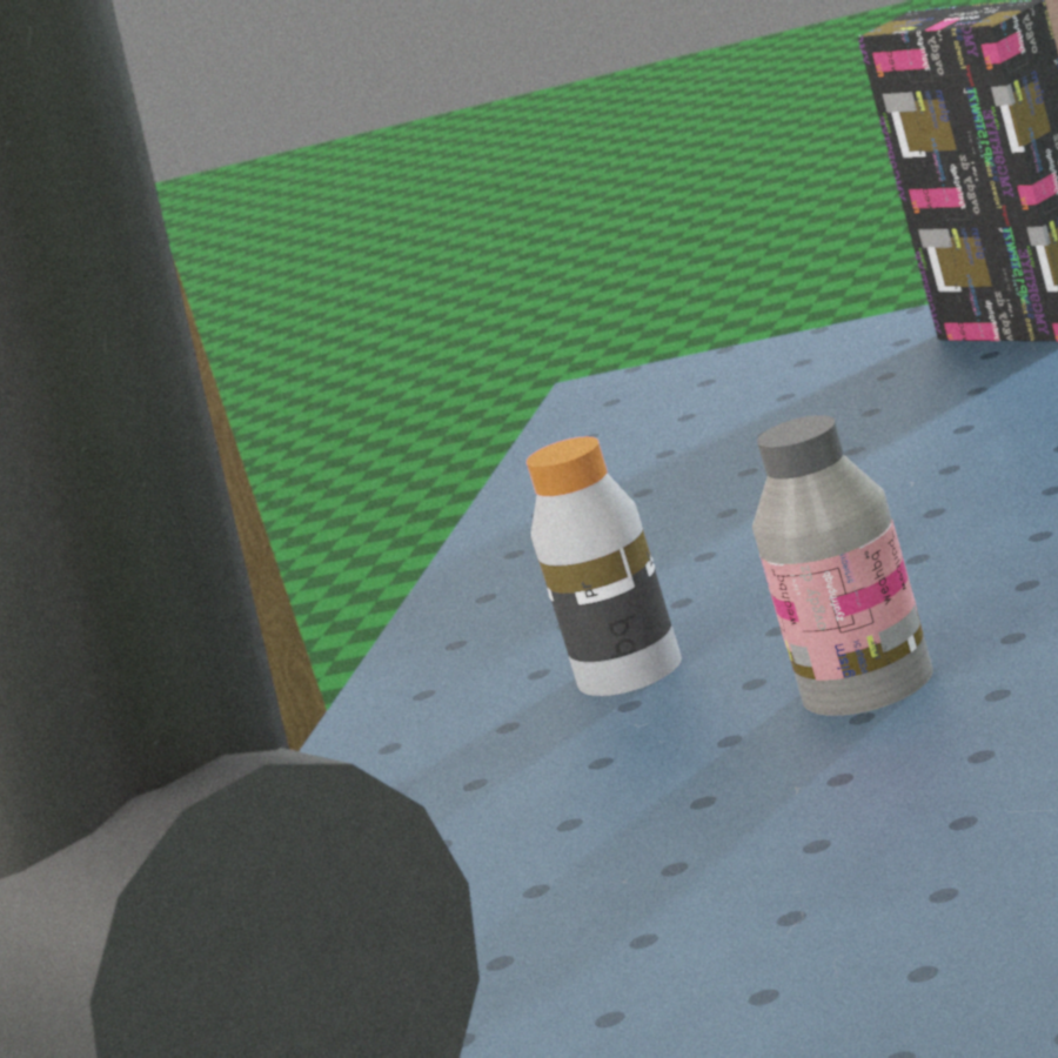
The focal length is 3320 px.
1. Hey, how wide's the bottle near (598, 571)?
approximately 0.04 metres
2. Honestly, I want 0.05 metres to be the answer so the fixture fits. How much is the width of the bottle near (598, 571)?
approximately 0.04 metres
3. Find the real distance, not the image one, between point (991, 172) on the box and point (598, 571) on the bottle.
approximately 0.38 metres
